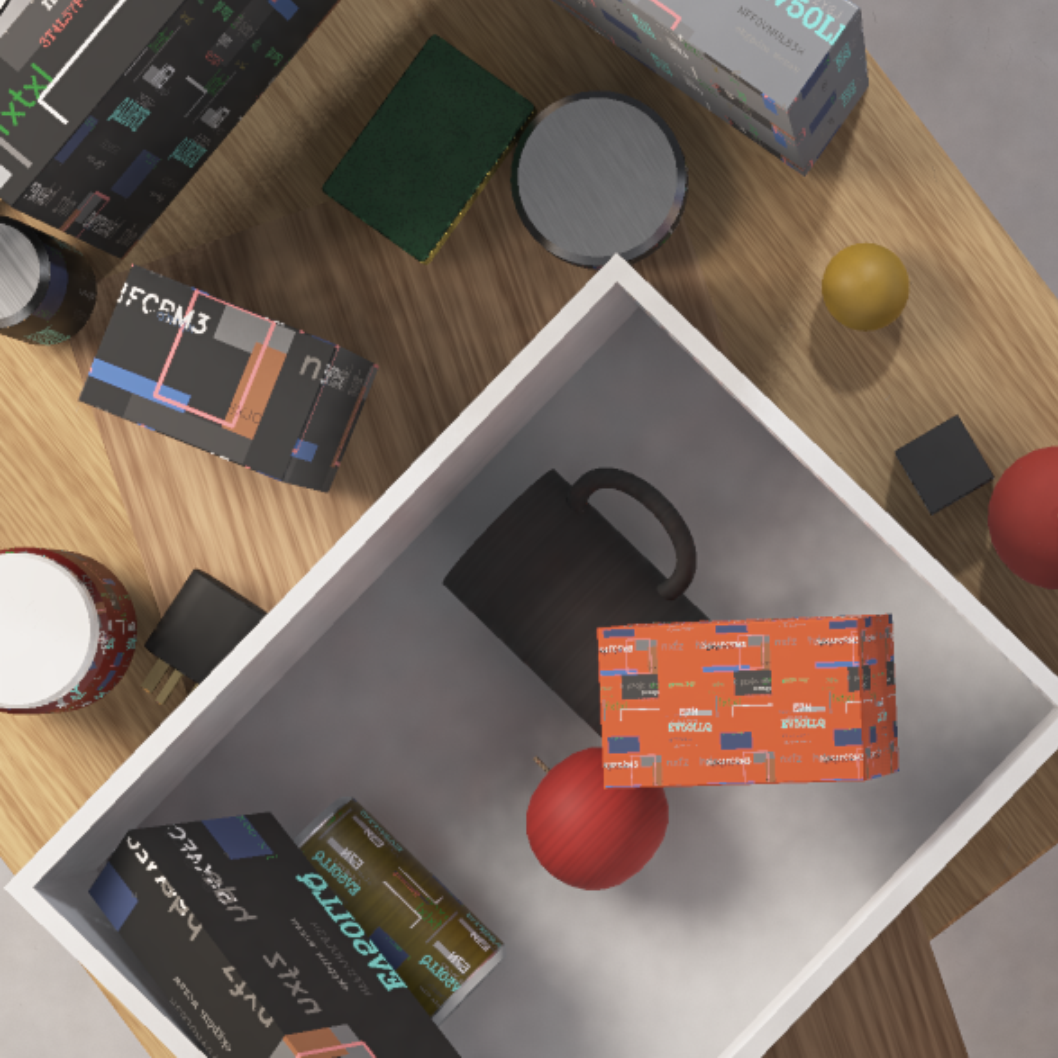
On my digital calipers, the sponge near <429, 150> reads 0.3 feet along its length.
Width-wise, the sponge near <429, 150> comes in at 0.2 feet.
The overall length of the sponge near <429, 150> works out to 0.3 feet.
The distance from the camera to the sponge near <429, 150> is 7.4 feet.
